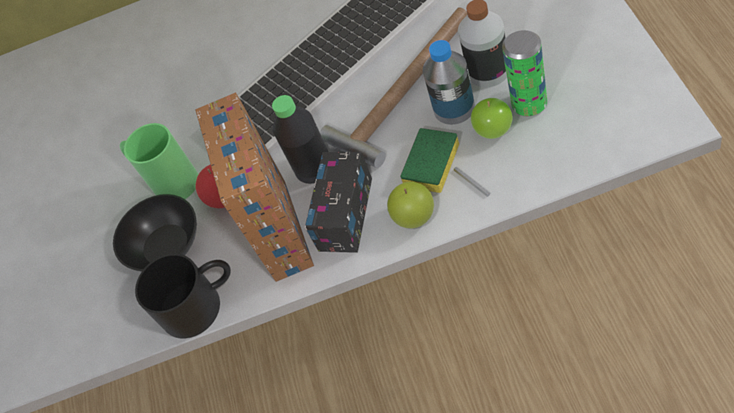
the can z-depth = 1.22 metres
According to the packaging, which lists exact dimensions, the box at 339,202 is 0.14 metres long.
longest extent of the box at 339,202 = 0.14 metres
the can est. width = 0.05 metres
